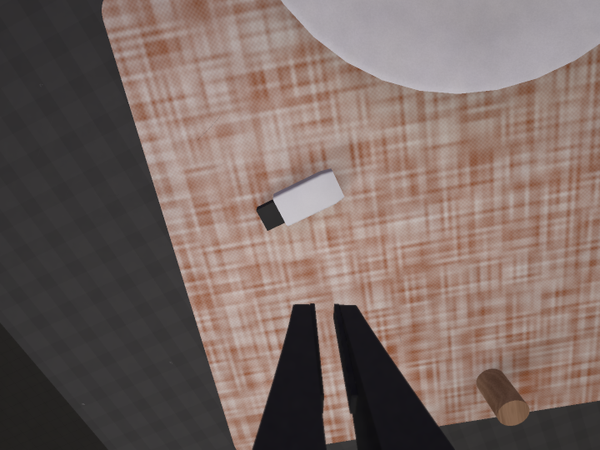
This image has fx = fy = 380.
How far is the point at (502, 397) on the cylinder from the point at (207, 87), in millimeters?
roughly 255 millimetres
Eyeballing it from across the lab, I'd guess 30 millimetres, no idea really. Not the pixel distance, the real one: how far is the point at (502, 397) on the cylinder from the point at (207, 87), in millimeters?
roughly 255 millimetres
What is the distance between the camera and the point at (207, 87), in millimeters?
roughly 200 millimetres
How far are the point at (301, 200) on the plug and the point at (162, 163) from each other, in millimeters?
roughly 79 millimetres
